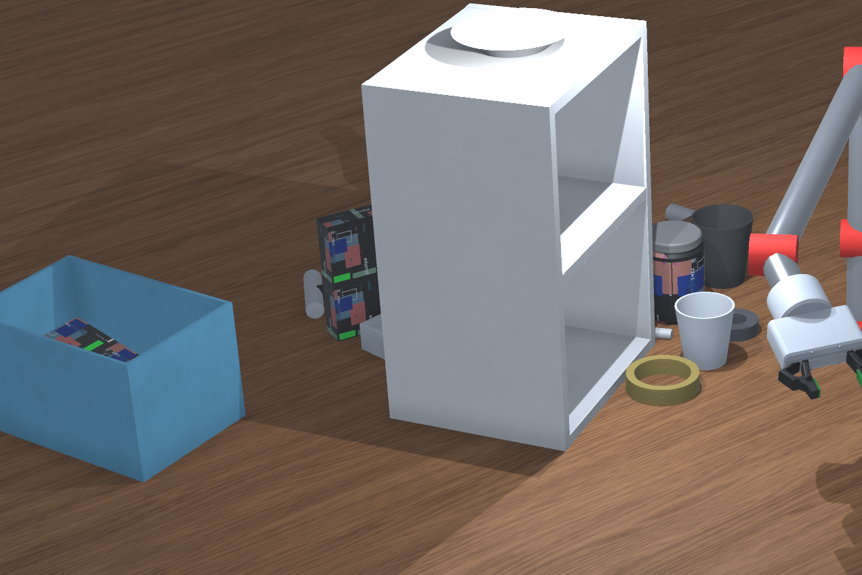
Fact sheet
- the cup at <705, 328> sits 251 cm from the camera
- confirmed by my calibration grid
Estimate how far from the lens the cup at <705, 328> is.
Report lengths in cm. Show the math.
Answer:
Distance = 251.0 cm (from the question)
No estimate is needed, so the answer is 251.0 cm.
